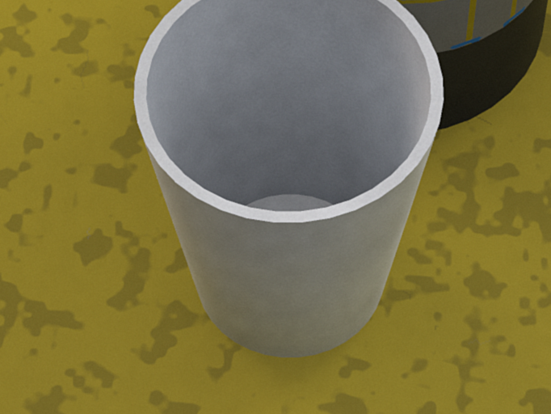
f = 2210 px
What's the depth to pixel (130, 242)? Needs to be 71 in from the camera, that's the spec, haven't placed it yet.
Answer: Approx. 24.4 in
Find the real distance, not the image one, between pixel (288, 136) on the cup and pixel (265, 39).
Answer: Approx. 1.6 in
